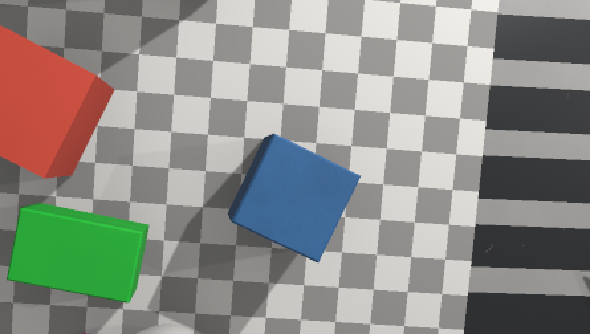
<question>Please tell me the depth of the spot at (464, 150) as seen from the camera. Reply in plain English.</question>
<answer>The camera is separated from the spot at (464, 150) by 28.3 cm.</answer>
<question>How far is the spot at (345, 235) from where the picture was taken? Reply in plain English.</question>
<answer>The camera sees the spot at (345, 235) at a depth of 27.4 cm.</answer>
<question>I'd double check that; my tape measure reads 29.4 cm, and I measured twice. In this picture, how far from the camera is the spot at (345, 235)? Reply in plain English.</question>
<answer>Relative to the camera, the spot at (345, 235) sits at a depth of 29.4 cm.</answer>
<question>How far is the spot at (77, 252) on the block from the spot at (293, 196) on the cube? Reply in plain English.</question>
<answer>The vector from the spot at (77, 252) on the block to the spot at (293, 196) on the cube has a length of 10.1 cm.</answer>
